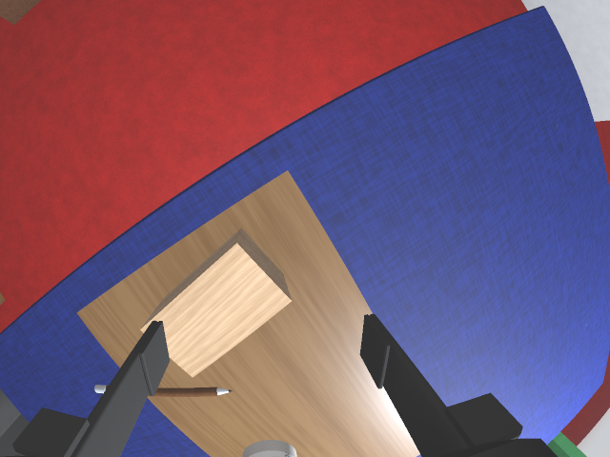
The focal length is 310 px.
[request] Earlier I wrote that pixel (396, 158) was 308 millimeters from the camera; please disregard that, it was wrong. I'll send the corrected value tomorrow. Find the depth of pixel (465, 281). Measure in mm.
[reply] 252 millimeters
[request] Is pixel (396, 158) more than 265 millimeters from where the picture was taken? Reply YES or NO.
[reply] NO
